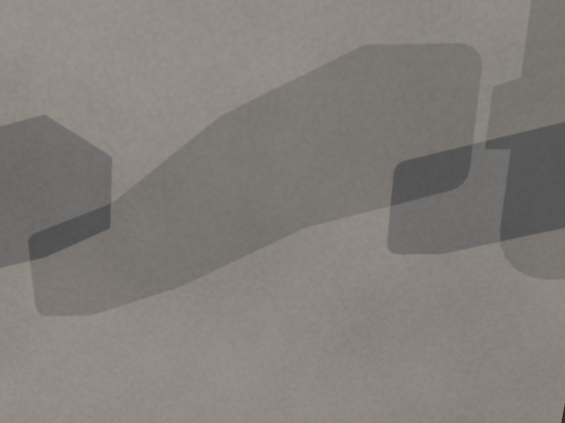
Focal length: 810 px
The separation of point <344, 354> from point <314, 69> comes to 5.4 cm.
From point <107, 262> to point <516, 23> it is 7.9 cm.
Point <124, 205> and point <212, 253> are 1.8 cm apart.
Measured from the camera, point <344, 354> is 15.3 cm away.
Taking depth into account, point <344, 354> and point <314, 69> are 5.4 cm apart.
